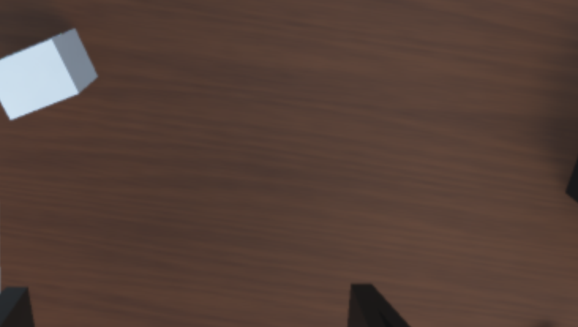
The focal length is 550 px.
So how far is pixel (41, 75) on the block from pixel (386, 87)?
It's about 131 mm.
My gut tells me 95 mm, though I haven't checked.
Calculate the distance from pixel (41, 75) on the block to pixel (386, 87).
roughly 131 mm
